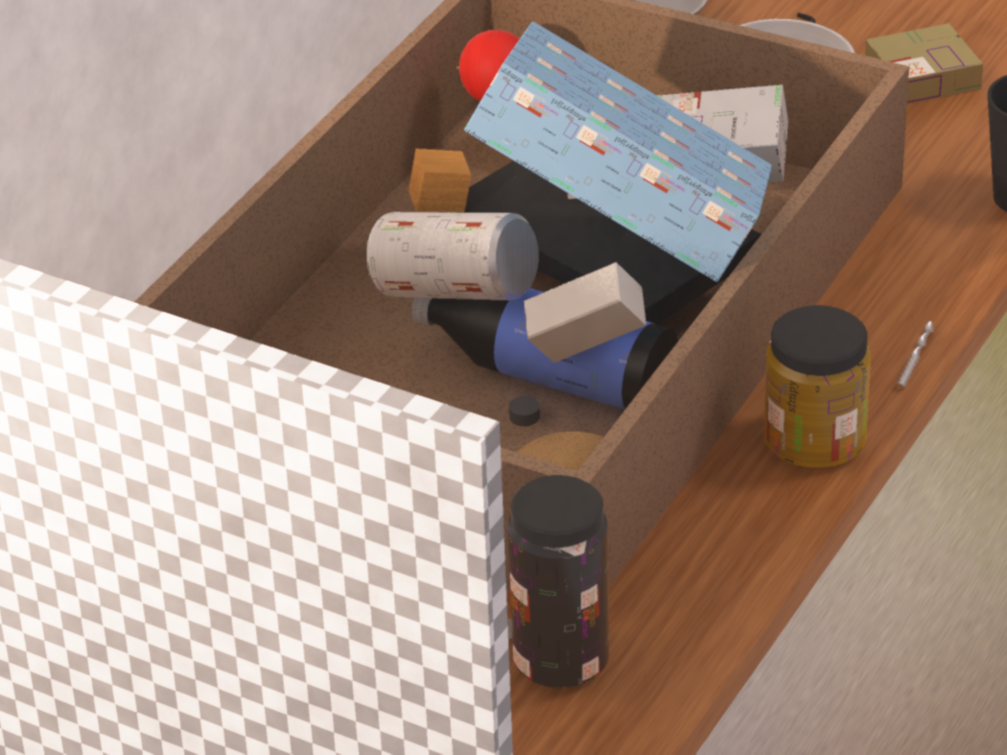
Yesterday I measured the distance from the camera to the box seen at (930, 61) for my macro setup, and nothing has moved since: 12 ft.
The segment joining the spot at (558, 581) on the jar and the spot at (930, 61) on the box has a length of 4 ft.
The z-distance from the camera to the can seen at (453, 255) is 10 ft.
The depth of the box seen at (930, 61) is 12 ft.
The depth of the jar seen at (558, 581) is 9 ft.
